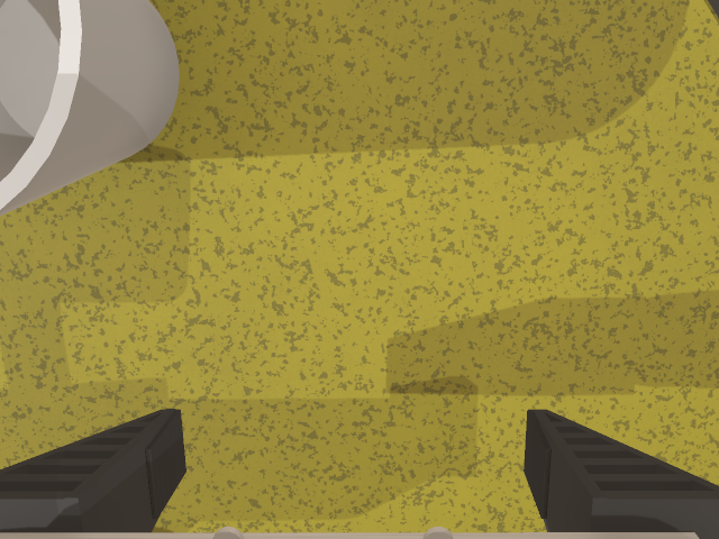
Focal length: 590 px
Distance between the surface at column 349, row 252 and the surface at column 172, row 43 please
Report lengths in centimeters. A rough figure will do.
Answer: 7cm
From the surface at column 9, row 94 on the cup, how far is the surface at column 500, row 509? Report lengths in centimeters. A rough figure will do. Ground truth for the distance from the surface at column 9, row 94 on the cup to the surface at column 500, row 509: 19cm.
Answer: 19cm
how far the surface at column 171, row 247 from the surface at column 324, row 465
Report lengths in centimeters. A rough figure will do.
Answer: 8cm
